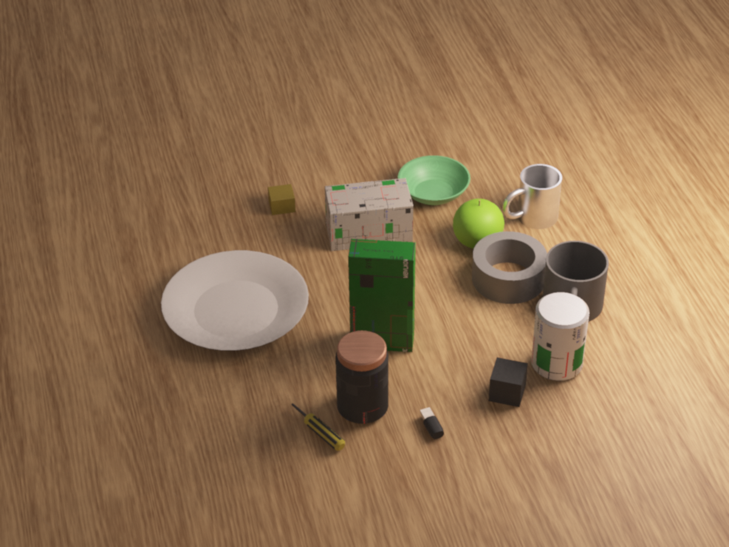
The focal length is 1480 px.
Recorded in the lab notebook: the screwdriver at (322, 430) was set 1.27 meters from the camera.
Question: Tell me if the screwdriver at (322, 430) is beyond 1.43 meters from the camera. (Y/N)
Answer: N

